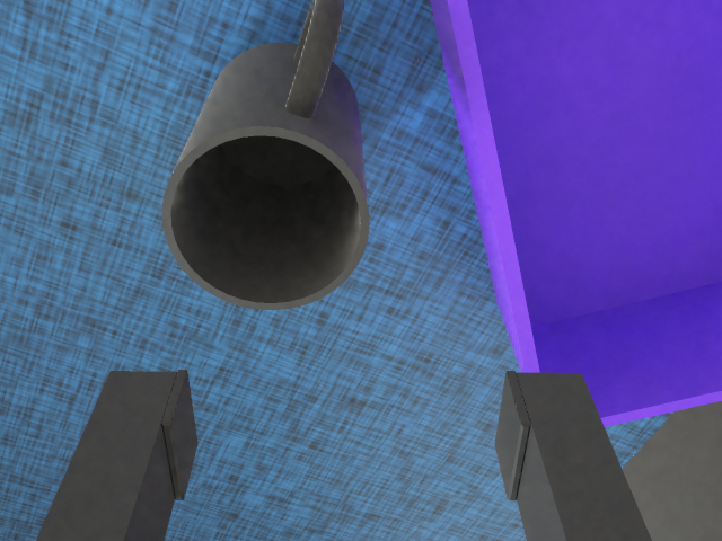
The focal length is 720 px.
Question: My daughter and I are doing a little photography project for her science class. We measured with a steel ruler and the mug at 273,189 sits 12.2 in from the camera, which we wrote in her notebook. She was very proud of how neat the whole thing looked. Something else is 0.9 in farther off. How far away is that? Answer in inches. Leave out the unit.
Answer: 13.1

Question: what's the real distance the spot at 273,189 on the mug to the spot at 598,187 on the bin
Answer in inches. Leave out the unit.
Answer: 5.7

